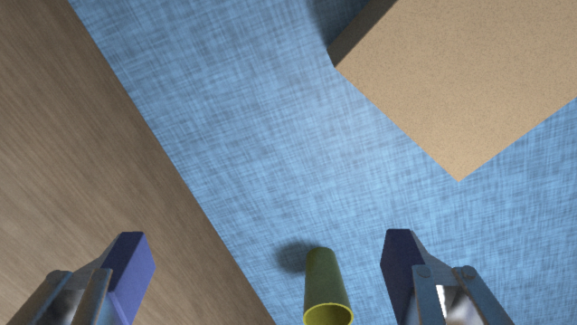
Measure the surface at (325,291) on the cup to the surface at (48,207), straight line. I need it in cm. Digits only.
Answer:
36.6
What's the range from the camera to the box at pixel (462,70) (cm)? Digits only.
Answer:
29.5
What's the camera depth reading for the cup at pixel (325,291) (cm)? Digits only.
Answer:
43.3
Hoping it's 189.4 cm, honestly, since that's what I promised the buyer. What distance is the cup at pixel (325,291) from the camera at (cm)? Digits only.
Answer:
43.3
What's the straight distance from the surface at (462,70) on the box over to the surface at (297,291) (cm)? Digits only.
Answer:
43.4
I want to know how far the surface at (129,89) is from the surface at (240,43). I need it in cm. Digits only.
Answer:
13.9
